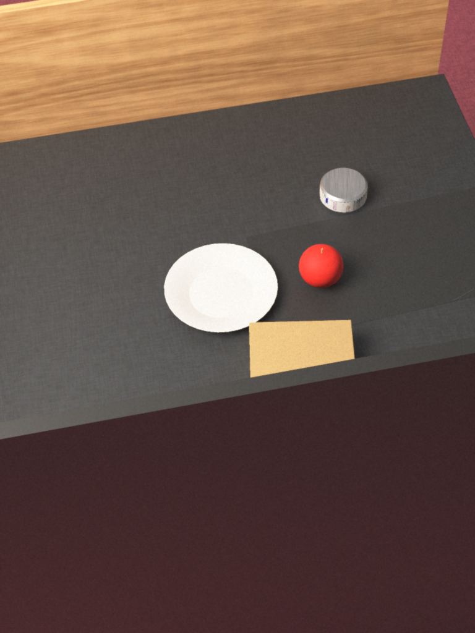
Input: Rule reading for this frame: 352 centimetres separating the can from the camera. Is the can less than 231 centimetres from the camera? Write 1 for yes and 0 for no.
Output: 0
